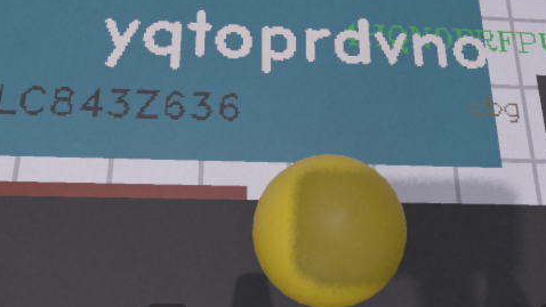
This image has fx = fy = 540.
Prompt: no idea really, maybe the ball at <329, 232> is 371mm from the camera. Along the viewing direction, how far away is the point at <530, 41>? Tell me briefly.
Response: About 203mm from the camera.

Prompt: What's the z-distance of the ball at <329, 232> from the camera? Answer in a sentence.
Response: The depth is 129mm.

